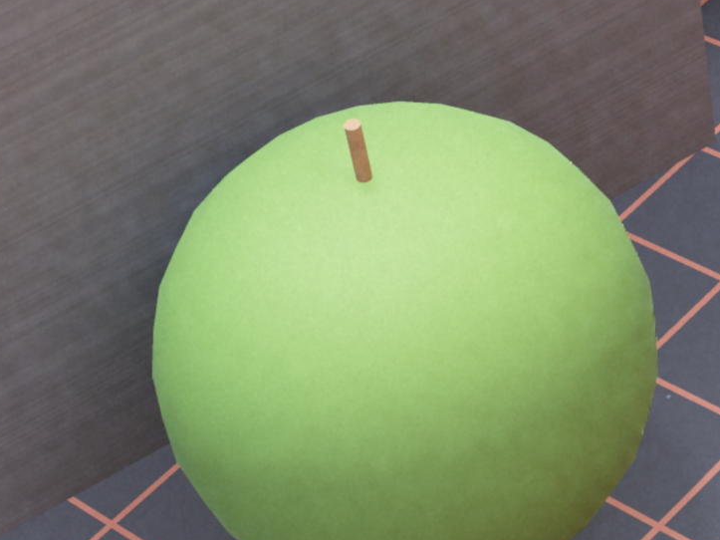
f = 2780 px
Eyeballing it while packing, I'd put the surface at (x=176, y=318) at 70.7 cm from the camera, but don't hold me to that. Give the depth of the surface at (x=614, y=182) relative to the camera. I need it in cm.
50.1
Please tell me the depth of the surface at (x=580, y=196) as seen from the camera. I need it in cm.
41.5
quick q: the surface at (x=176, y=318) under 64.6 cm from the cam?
Yes.
